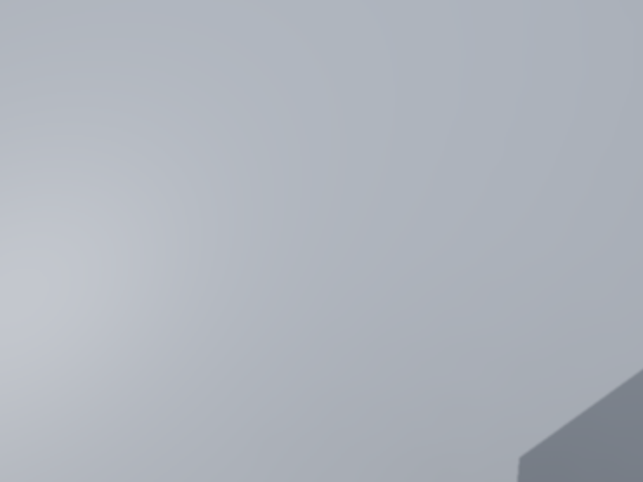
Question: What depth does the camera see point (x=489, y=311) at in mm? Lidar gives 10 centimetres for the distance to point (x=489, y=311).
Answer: You said it's 100 mm.

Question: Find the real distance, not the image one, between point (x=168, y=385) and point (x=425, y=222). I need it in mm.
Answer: 53 mm

